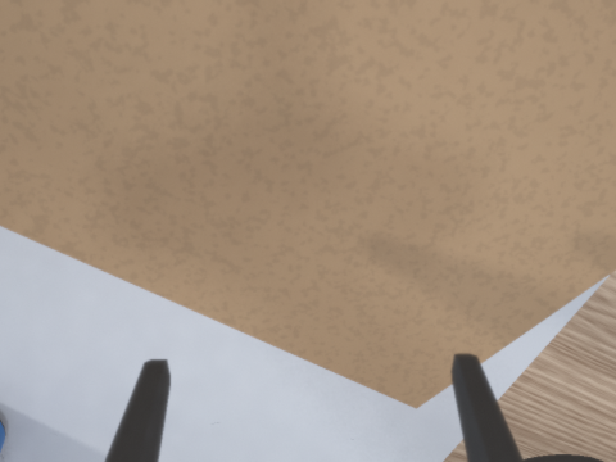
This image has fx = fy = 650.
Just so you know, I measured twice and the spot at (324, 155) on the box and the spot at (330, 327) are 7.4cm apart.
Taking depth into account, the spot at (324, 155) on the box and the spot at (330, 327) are 7.4cm apart.
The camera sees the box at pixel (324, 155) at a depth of 18.3cm.
